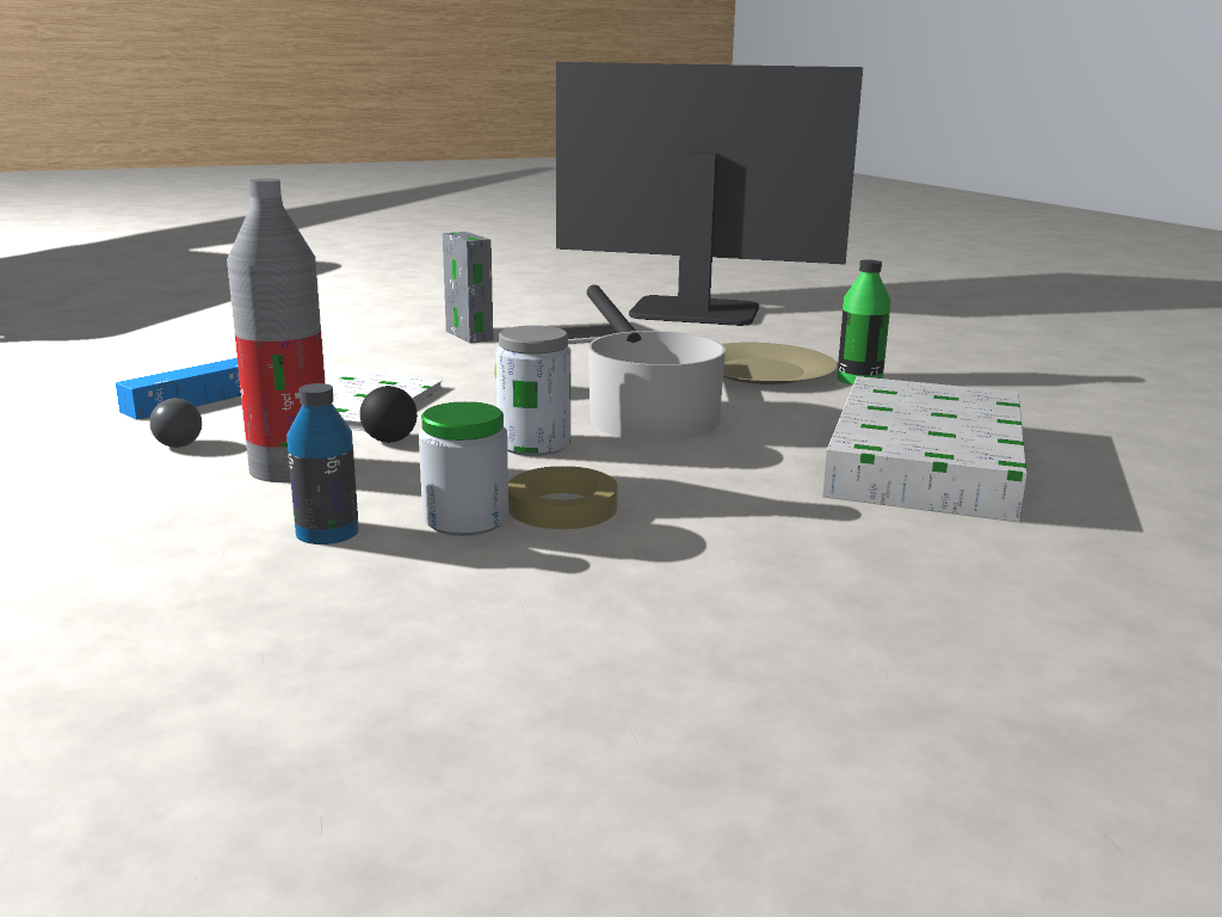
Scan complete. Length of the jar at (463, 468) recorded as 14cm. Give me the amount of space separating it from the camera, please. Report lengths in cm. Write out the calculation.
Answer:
Actual size ≈ 14.0 cm (from the question)
Opposite edges: (463, 401), (463, 535)
Apparent size = 535 − 401 = 134 px
Focal length ≈ 1100 px
Distance = focal length × actual size ÷ apparent size = 1100 × 14.0 ÷ 134 = 114.9 cm
